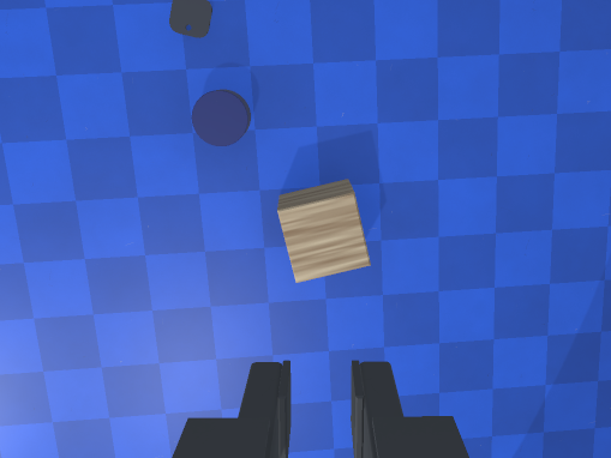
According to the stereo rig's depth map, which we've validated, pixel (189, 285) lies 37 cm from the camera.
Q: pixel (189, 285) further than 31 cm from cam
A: yes
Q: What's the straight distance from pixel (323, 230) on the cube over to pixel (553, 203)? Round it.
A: 15 cm
